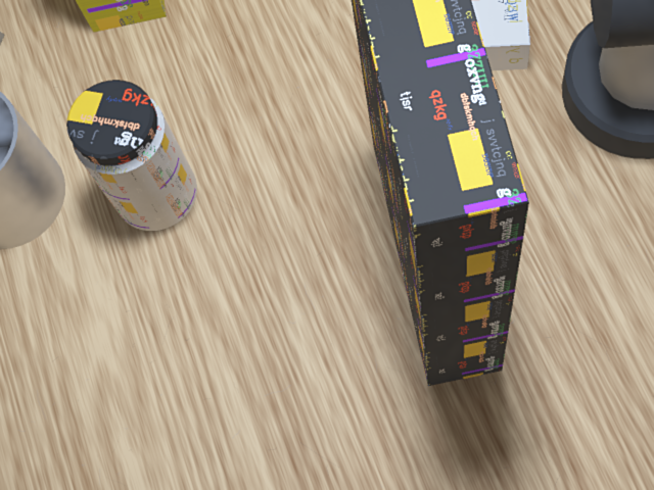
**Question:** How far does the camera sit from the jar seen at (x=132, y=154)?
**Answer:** Roughly 27.6 in.

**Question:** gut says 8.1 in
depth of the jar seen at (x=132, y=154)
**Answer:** It's about 27.6 in away.

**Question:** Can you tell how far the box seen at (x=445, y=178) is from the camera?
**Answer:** Approximately 19 in.

